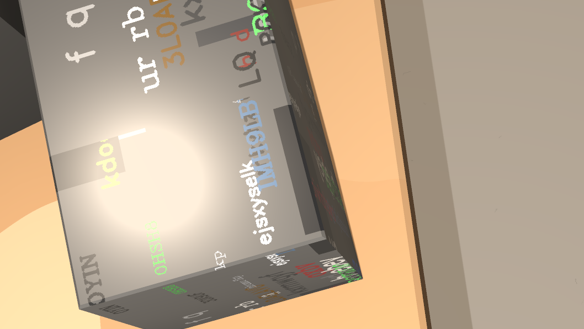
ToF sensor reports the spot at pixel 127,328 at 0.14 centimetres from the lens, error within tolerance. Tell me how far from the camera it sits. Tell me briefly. Roughly 36.7 centimetres. The 0.14 centimetres figure must have the wrong number or unit.
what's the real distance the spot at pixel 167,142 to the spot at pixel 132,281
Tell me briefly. Close to 3.6 centimetres.
